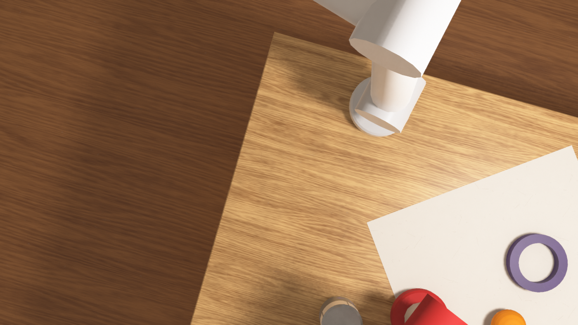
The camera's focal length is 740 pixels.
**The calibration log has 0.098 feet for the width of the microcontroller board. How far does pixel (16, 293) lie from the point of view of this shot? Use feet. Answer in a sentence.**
Its depth is about 6.9 feet.

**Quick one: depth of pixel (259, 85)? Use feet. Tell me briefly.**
Around 4.7 feet.

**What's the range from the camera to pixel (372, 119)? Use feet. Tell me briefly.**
4.2 feet.

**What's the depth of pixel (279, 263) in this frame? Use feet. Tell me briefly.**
4.7 feet from the camera.

